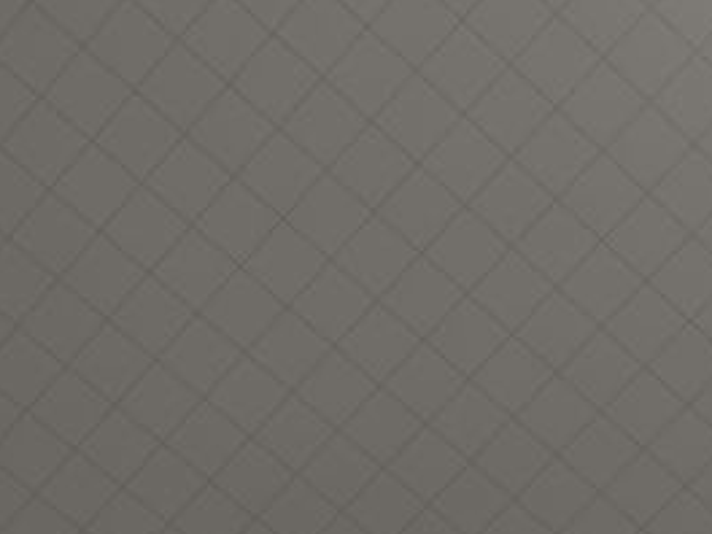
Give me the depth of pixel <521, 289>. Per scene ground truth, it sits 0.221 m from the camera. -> 0.221 m
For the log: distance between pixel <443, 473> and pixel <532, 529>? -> 0.021 m
